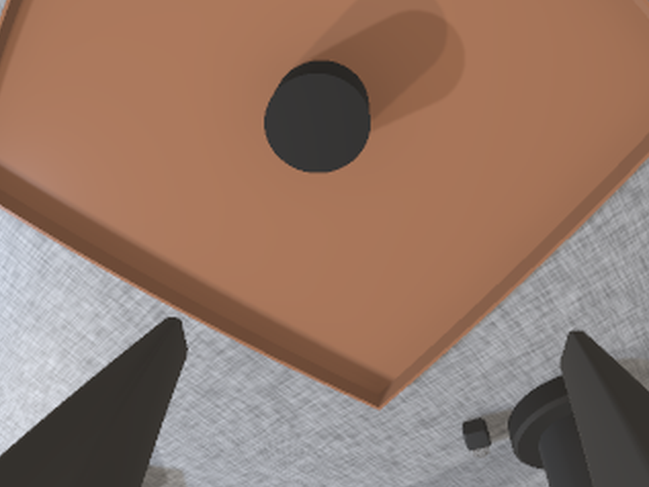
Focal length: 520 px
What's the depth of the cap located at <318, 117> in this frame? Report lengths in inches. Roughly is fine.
8 in, roughly.

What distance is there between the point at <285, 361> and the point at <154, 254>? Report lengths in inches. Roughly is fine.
Around 4 in.

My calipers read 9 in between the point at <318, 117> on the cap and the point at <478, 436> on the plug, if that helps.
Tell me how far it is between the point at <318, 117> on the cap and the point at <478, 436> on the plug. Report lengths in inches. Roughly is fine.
From what you told me, 9 in.

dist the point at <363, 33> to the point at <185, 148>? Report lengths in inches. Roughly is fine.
Straight line: 4 in.

